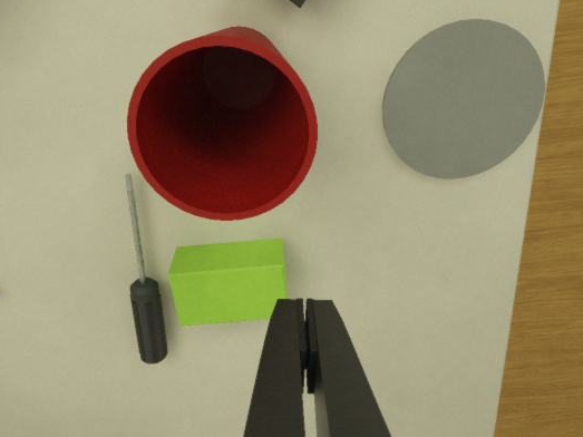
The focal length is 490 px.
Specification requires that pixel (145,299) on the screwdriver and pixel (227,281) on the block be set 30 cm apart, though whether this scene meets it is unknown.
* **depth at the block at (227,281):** 29.2 cm
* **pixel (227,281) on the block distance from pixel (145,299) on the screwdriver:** 6.2 cm
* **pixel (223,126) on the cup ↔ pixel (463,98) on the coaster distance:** 13.4 cm
